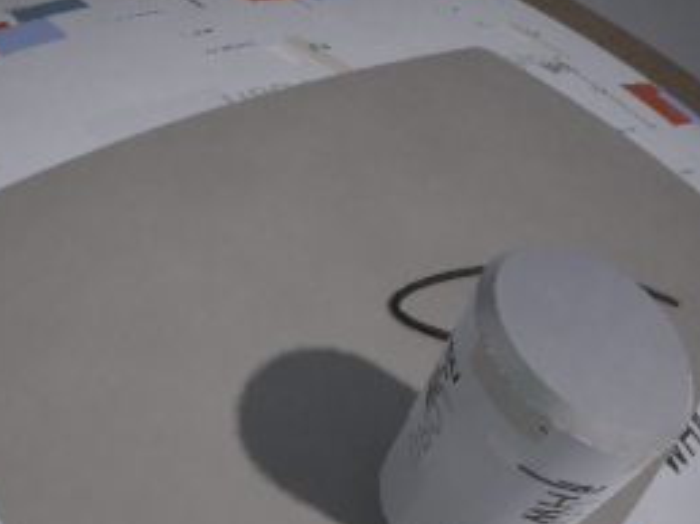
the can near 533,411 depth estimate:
14 cm.
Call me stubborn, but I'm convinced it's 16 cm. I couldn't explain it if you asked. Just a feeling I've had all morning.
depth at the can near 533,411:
14 cm.
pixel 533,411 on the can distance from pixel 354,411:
12 cm.
